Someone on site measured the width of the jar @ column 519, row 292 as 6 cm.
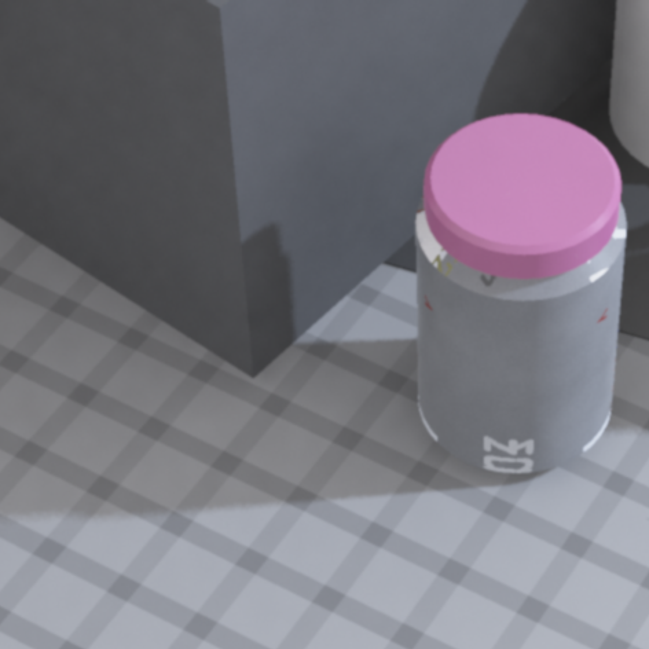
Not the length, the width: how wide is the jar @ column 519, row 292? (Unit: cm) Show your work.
Physical span = 6.0 cm (from the question)
There's nothing to calculate: the width is 6.0 cm.
